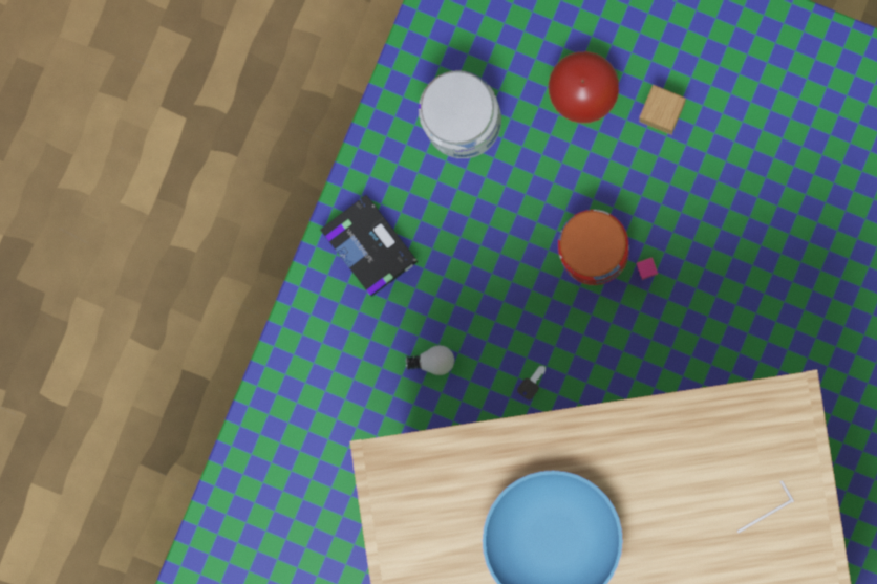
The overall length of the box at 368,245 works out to 0.1 metres.
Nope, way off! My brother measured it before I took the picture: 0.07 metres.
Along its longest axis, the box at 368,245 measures 0.07 metres.
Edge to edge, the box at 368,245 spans 0.05 metres.
